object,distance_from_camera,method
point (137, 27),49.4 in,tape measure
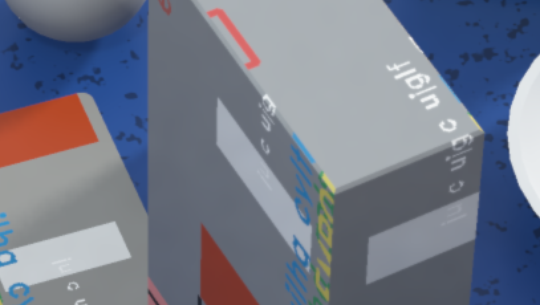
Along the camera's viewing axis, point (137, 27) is 49.4 in out.
